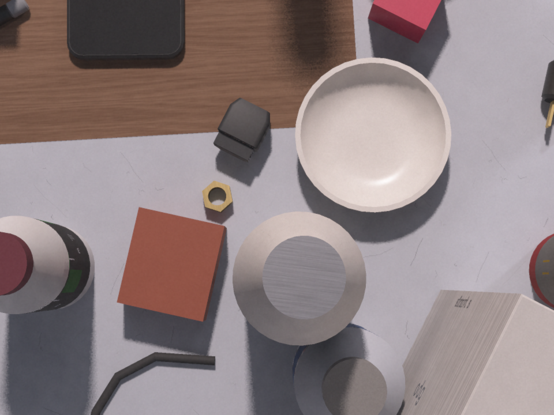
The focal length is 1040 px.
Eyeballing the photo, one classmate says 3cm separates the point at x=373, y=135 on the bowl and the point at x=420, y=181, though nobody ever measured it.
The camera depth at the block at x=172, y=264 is 58cm.
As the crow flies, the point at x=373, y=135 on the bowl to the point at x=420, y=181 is 4cm.
